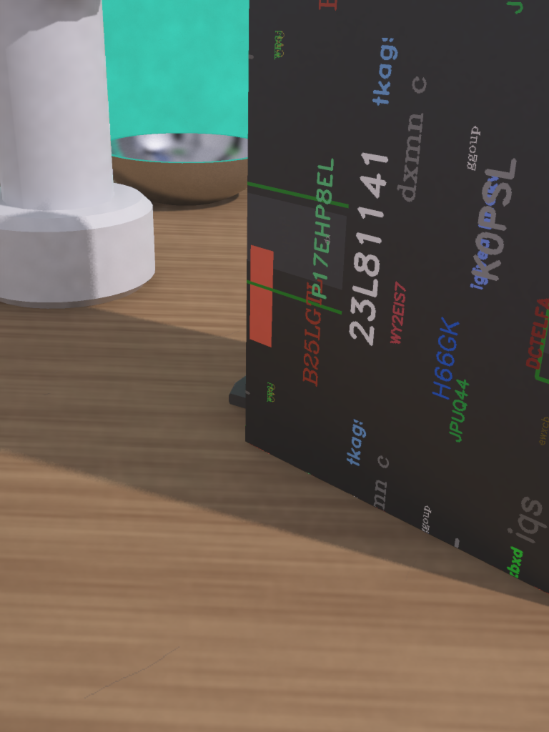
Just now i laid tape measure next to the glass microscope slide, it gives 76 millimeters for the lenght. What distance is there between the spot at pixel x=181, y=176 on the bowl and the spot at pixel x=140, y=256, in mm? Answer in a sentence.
The vector from the spot at pixel x=181, y=176 on the bowl to the spot at pixel x=140, y=256 has a length of 120 millimeters.
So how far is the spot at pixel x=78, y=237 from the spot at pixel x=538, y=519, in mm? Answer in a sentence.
The segment joining the spot at pixel x=78, y=237 and the spot at pixel x=538, y=519 has a length of 197 millimeters.
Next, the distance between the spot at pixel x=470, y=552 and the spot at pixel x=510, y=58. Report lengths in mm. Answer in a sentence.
Taking depth into account, the spot at pixel x=470, y=552 and the spot at pixel x=510, y=58 are 101 millimeters apart.
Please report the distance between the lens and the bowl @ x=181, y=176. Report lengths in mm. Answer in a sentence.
The bowl @ x=181, y=176 is at a depth of 419 millimeters.
